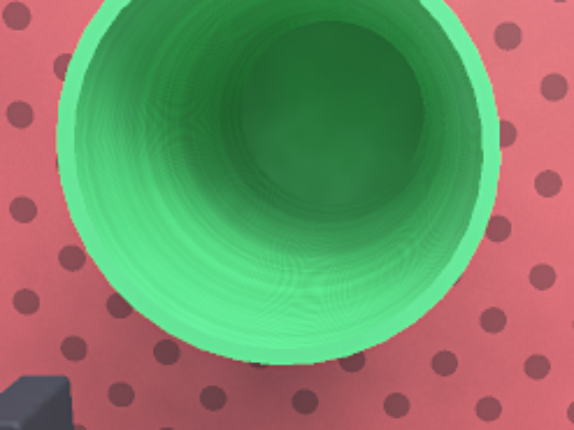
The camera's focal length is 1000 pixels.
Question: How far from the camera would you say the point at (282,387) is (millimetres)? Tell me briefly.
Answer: Seen from the camera, the point at (282,387) lies at a depth of 281 mm.

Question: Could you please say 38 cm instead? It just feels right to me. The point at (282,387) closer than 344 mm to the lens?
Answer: yes

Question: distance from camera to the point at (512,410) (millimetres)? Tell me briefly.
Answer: Seen from the camera, the point at (512,410) lies at a depth of 273 mm.

